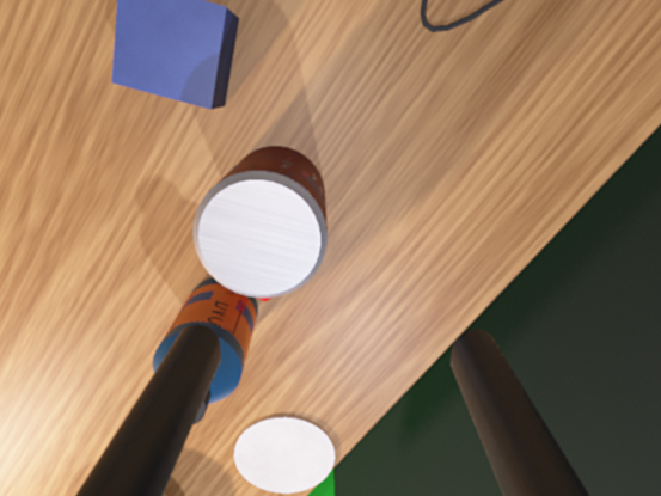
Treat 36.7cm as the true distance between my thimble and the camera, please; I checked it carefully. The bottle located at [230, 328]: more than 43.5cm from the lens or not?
No
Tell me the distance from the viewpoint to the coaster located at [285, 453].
42.3cm from the camera.
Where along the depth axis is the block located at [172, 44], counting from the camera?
Looks like 25.6cm.
